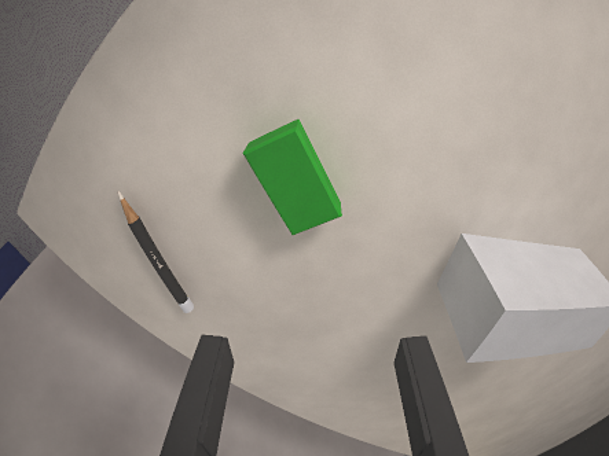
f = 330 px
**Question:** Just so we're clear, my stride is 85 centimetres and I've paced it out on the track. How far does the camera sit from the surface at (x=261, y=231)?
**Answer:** 16.5 centimetres

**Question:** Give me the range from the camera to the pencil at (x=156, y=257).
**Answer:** 17 centimetres

